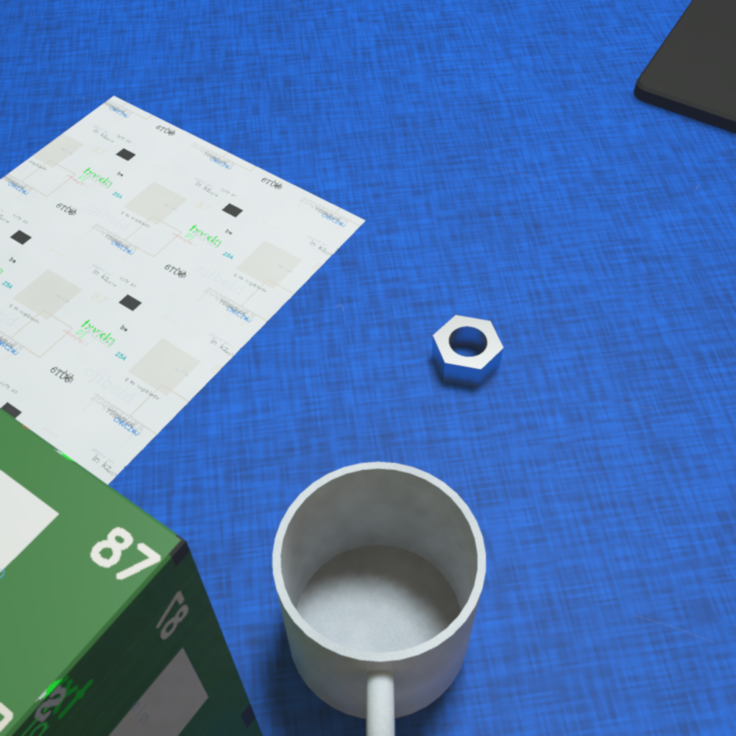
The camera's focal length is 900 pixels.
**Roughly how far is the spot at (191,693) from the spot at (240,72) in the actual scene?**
about 47.7 centimeters

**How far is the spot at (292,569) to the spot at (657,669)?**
about 16.3 centimeters

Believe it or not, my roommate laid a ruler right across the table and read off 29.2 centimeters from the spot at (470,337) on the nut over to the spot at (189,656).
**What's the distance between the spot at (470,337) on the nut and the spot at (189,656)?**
29.2 centimeters

